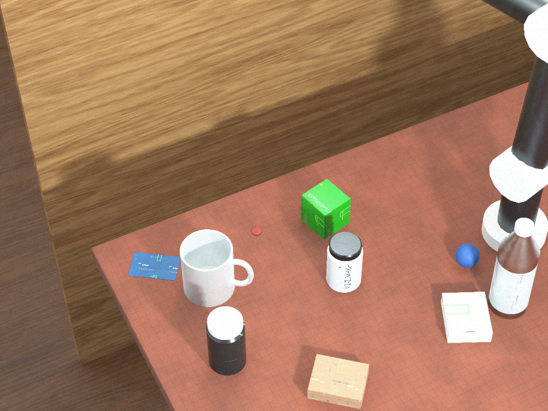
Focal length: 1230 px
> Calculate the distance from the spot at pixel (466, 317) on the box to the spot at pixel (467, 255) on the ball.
About 0.13 m
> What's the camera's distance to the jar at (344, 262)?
About 2.09 m
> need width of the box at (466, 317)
About 0.08 m
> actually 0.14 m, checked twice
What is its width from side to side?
0.14 m
